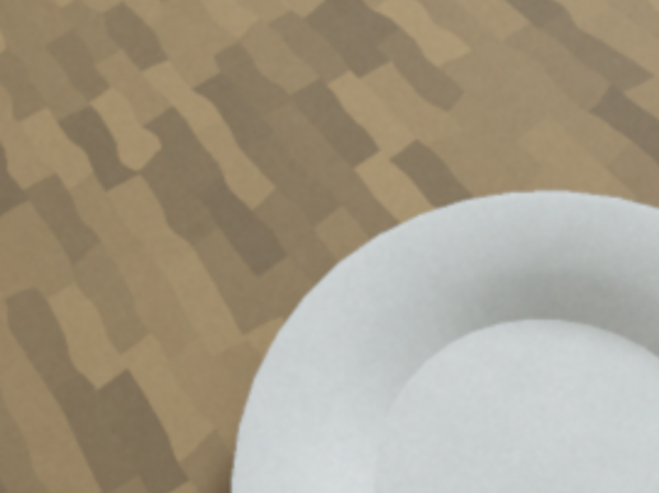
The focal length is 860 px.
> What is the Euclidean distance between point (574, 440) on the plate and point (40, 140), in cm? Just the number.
19.7
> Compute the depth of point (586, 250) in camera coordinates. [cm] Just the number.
22.6
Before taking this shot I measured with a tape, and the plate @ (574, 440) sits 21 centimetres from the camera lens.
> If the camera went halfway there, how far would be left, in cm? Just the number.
10.5
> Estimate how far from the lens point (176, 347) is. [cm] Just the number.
24.4
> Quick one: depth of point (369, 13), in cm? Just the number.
29.7
